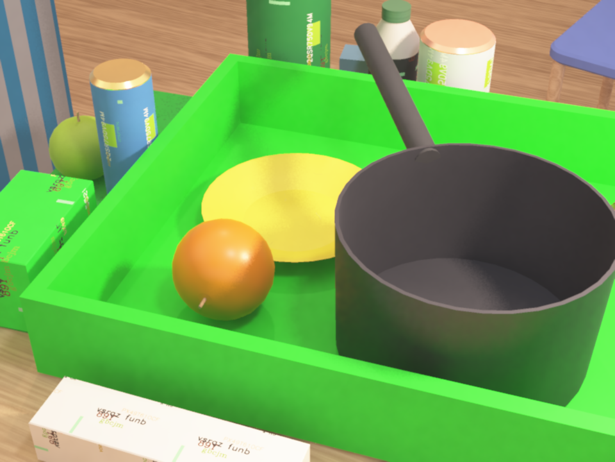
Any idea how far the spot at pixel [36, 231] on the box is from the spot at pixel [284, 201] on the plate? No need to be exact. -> 24 cm
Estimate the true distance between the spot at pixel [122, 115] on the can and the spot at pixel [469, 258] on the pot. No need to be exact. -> 32 cm
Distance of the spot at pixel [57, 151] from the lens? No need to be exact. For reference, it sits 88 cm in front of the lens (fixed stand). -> 88 cm
